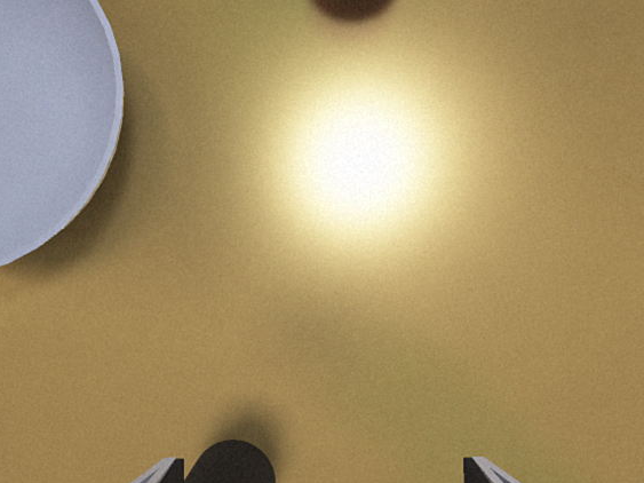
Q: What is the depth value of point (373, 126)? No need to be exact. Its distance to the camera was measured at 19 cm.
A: 19 cm
